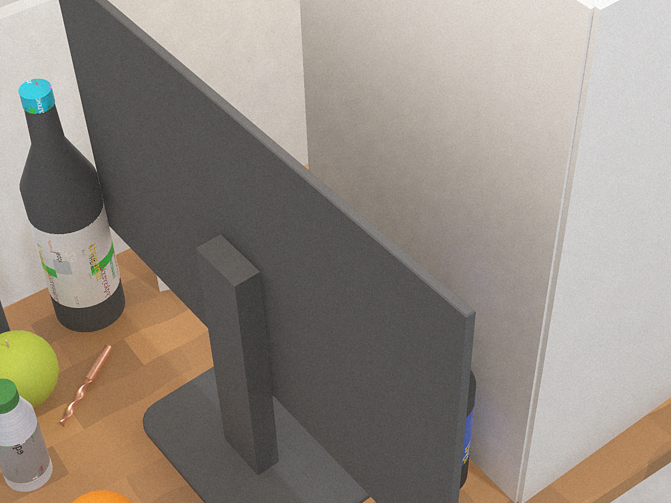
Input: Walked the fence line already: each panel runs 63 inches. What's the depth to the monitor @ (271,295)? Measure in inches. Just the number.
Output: 39.2
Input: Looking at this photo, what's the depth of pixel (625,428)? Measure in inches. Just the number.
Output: 47.6
